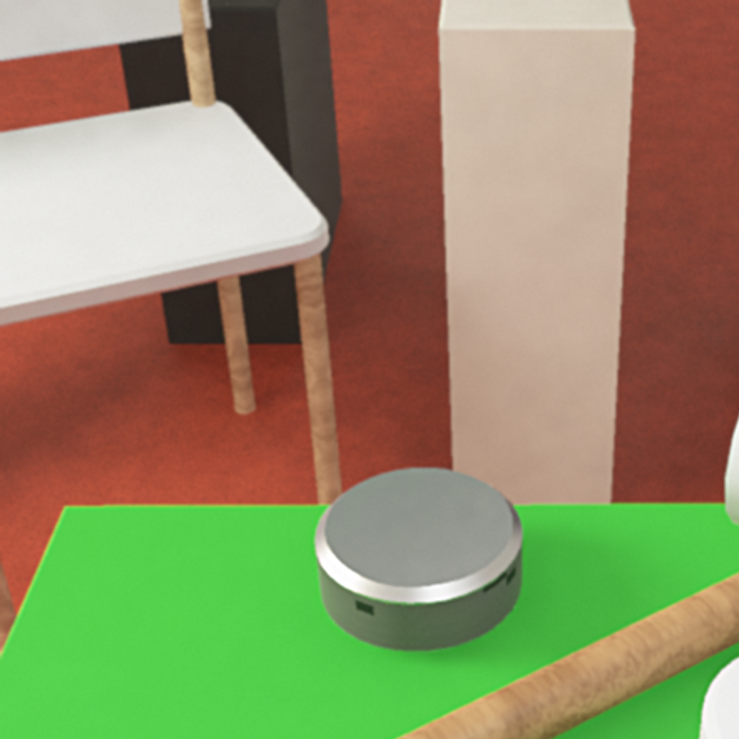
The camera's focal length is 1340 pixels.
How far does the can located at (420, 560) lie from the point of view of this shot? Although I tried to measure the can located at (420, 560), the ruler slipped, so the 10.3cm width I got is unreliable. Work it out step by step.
Physical size ≈ 8.1 cm
Opposite edges: (318, 560), (522, 560)
Size in the image = 522 - 318 = 204 px
Depth = focal length · physical size / size in the image = 1340 · 8.1 / 204 = 53.2 cm
